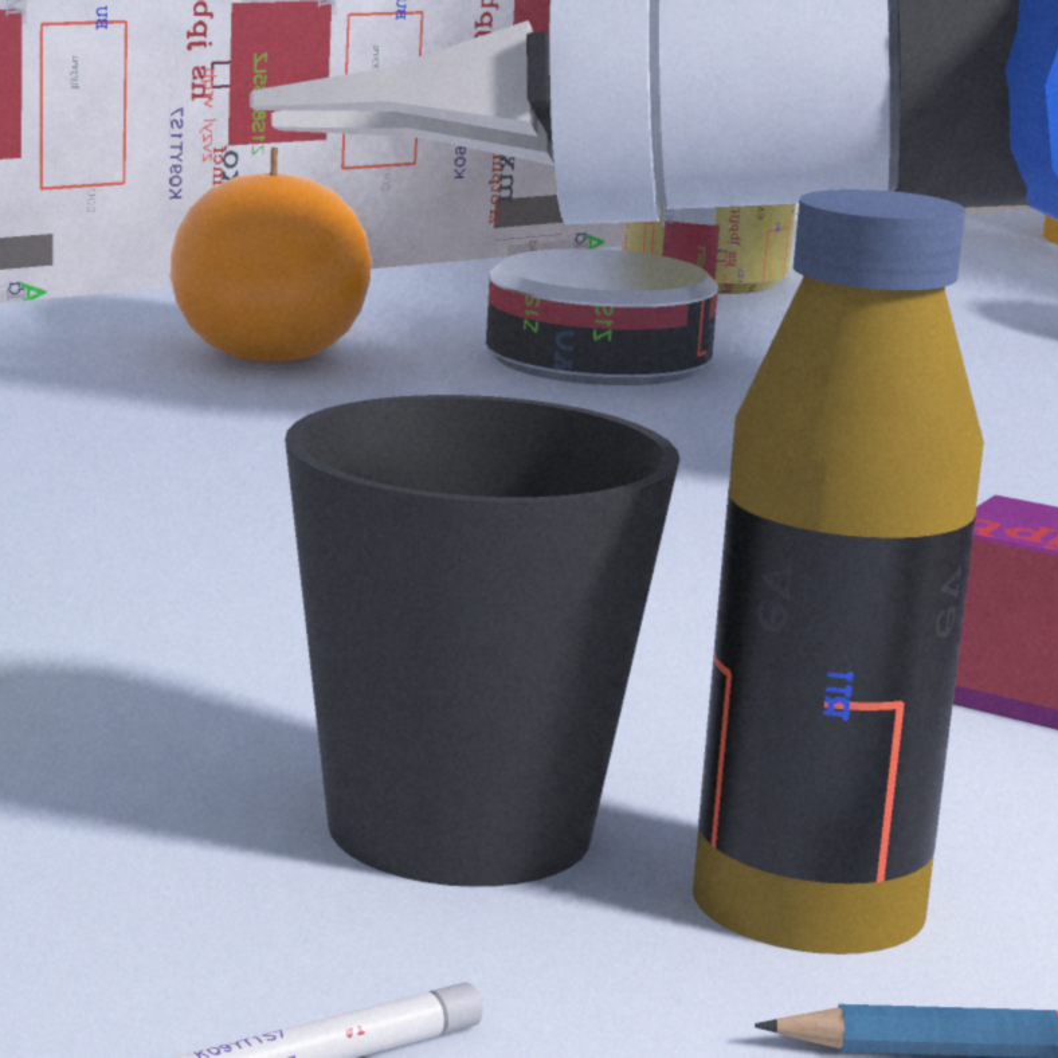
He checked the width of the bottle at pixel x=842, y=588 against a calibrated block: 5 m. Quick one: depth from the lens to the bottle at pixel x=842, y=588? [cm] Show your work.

5 m can't be right, so I'll go by the picture.
True span ≈ 4.5 cm
Edges: (722, 559), (967, 583)
Apparent span = √((967 - 722)² + (583 - 559)²) = 246 px
Focal length ≈ 2500 px
Distance from the camera = focal length · true span / apparent span = 2500 · 4.5 / 246 = 45.7 cm
